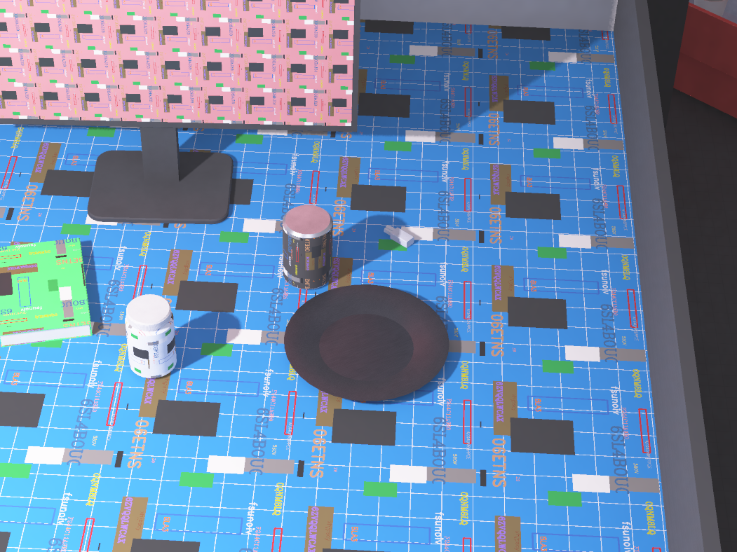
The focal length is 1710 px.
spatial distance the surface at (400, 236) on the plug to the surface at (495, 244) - 0.5 ft
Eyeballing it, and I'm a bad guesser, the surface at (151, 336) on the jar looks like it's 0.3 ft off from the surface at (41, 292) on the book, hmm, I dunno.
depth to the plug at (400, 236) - 8.6 ft
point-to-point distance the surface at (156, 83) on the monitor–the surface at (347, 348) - 1.6 ft
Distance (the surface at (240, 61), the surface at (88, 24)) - 0.8 ft
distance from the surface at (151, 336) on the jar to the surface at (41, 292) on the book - 0.8 ft
